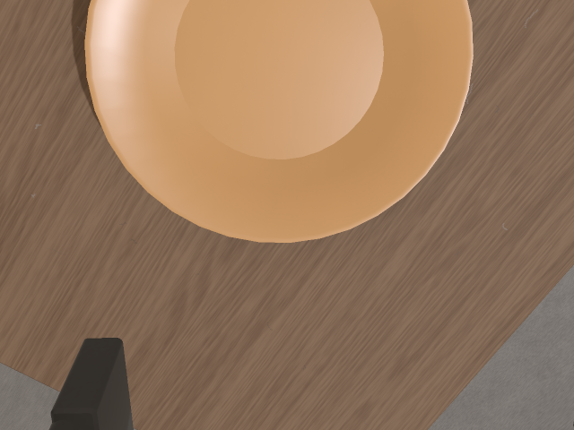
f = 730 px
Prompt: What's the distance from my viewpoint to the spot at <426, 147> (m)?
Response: about 0.366 m

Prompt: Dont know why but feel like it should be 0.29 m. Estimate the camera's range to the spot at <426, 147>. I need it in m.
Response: about 0.366 m

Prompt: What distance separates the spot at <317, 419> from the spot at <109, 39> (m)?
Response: about 0.257 m

